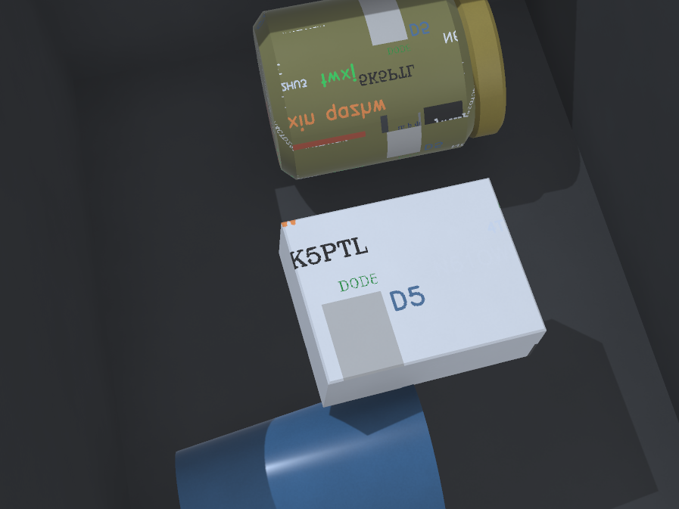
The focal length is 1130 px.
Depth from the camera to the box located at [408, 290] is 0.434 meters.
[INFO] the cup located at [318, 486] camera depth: 0.427 meters
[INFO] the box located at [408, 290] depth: 0.434 meters
